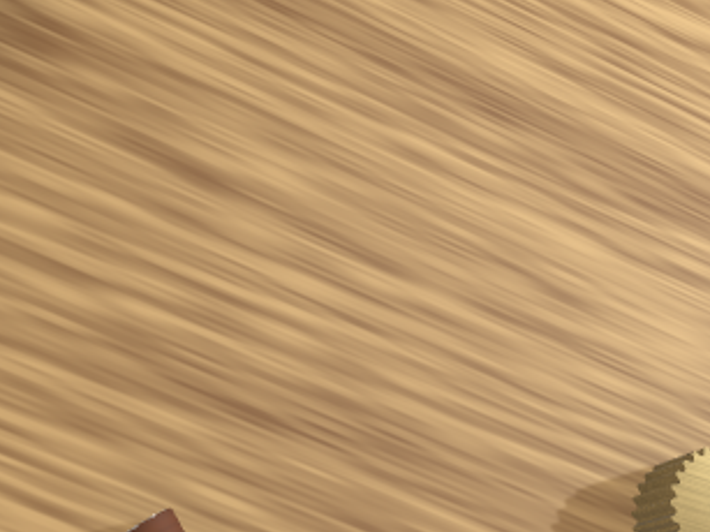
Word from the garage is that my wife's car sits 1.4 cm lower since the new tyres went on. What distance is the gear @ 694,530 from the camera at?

27.7 cm

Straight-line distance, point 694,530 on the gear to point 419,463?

7.5 cm

